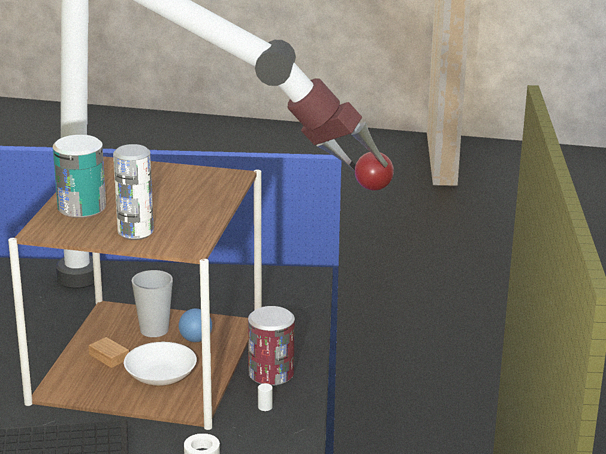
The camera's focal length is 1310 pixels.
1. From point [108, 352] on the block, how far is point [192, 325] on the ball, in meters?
Around 0.14 m, point to point.
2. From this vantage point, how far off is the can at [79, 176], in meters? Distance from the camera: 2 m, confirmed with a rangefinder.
Based on your figure, 2 m.
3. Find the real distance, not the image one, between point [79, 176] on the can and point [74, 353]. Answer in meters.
0.37 m
